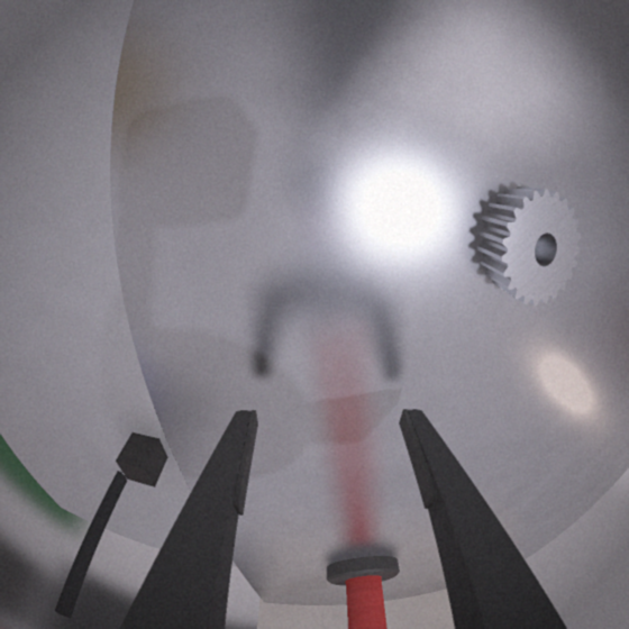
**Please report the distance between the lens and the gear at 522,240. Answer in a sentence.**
The z-distance from the camera to the gear at 522,240 is 0.078 metres.

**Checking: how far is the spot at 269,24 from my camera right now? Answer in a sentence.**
Along the camera's viewing axis, the spot at 269,24 is 0.062 metres out.

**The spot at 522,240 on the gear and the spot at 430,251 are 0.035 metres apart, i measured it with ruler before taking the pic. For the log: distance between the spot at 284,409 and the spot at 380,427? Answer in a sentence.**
From the spot at 284,409 to the spot at 380,427 it is 0.049 metres.

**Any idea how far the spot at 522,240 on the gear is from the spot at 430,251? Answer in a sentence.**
The Euclidean distance from the spot at 522,240 on the gear to the spot at 430,251 measures 0.035 metres.

